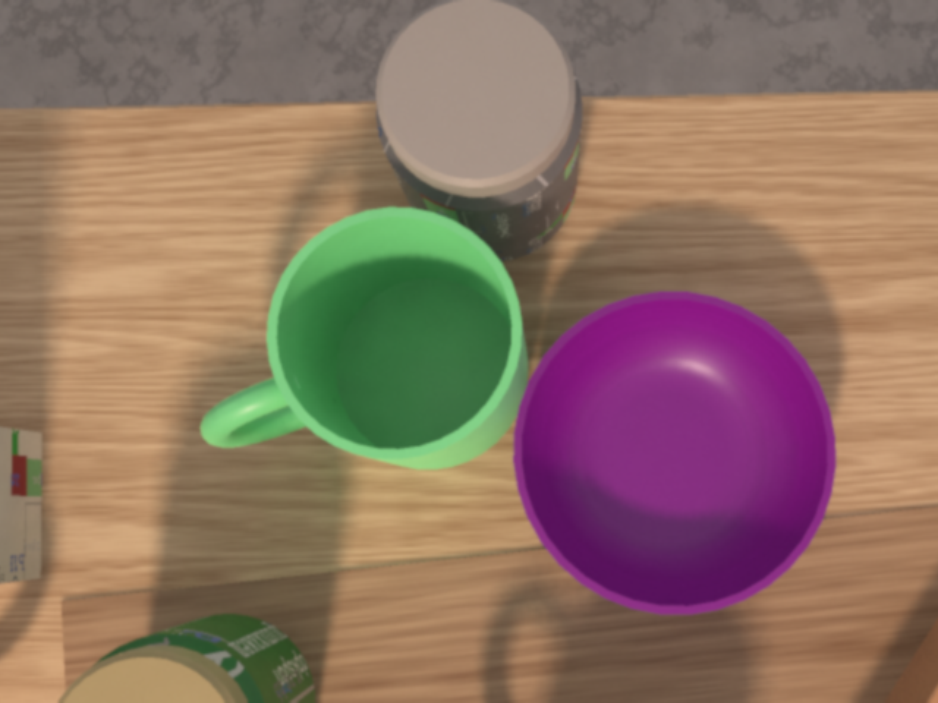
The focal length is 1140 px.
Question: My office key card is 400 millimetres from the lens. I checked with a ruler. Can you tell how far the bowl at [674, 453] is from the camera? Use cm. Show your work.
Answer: Actual size ≈ 11.5 cm
Endpoints: (513, 453), (834, 453)
Size in the image = 834 − 513 = 321 px
Depth = focal length × actual size ÷ size in the image = 1140 × 11.5 ÷ 321 = 40.8 cm
